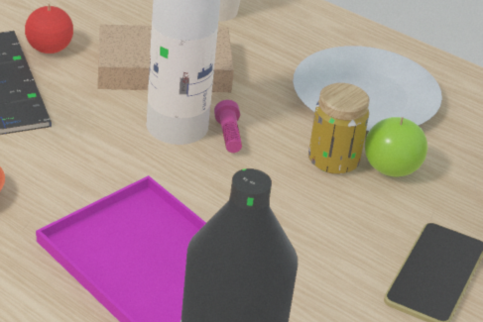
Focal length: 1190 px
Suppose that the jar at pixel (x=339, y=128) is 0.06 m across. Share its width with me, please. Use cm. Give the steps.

Actual size = 6.0 cm, as given
Answer: 6.0 cm
